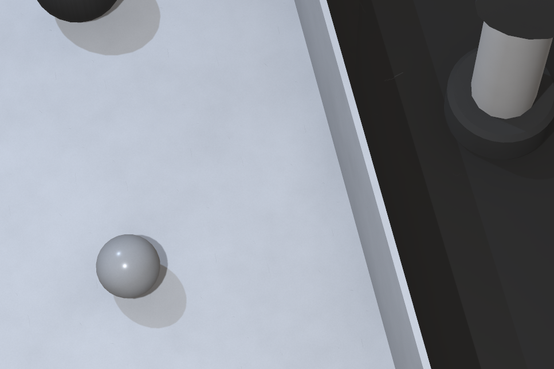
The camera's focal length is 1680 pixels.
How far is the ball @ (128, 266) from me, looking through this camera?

110 cm

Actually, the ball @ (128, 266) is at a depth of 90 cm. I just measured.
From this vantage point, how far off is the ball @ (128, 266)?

90 cm

